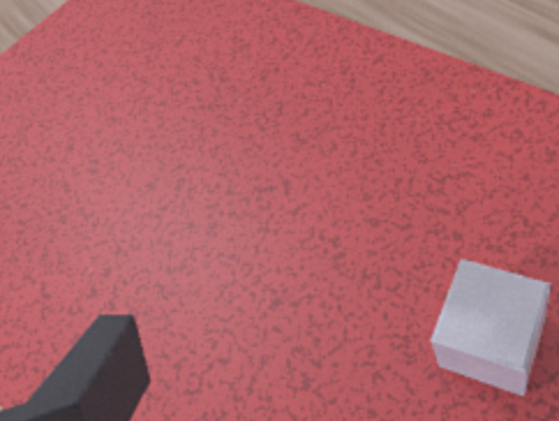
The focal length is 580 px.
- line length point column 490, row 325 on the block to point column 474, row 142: 3.6 in
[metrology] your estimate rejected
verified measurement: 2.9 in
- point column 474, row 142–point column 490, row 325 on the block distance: 2.9 in
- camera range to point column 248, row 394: 6.4 in
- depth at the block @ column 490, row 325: 5 in
